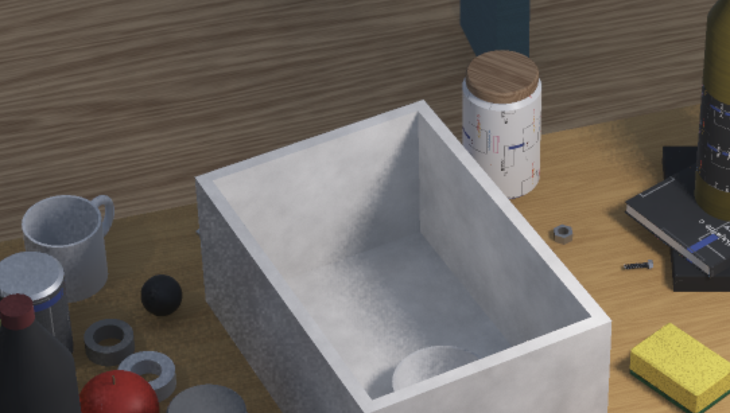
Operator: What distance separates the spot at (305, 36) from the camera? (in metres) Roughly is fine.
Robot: 4.4m
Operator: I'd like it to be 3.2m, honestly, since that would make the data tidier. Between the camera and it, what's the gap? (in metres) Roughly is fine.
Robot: 4.4m
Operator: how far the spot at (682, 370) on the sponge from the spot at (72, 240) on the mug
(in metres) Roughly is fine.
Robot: 0.7m
